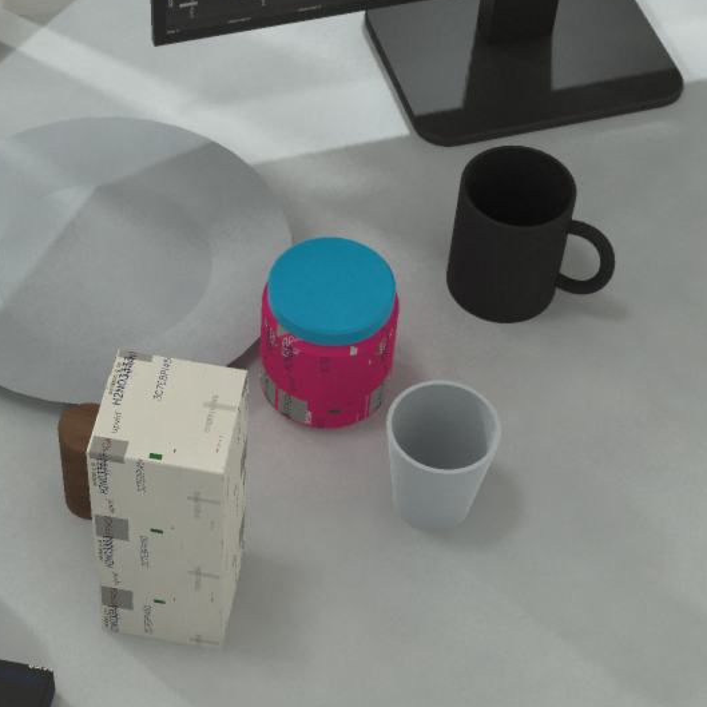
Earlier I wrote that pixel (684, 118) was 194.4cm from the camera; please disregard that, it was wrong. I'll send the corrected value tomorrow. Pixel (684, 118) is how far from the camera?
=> 140cm.
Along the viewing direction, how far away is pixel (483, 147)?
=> 136.8cm.
